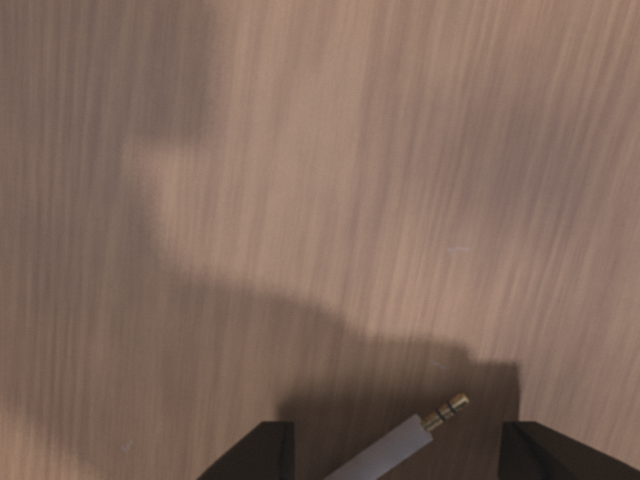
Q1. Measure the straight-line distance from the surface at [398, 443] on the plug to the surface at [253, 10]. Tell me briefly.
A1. ~113 millimeters

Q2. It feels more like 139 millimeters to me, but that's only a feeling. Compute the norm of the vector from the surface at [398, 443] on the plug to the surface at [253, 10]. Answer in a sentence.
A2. They're about 113 millimeters apart.

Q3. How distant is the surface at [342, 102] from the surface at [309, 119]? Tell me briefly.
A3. About 9 millimeters.

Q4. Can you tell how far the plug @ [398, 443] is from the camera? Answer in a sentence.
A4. It's about 114 millimeters away.

